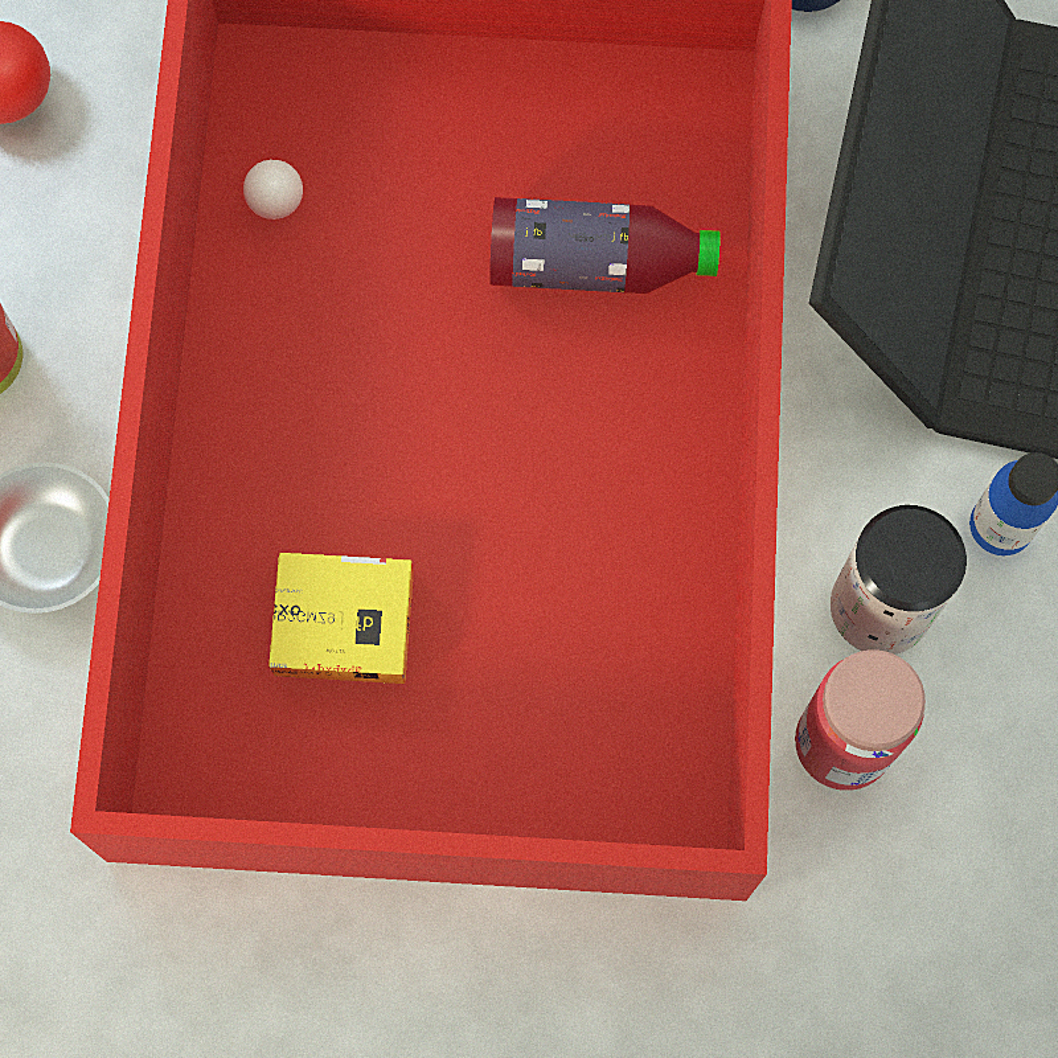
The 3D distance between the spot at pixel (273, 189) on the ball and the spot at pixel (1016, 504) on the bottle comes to 0.53 m.
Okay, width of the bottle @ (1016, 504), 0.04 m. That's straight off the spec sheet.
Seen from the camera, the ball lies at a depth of 1.48 m.
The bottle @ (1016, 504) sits 1.37 m from the camera.
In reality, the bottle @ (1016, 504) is 0.04 m wide.
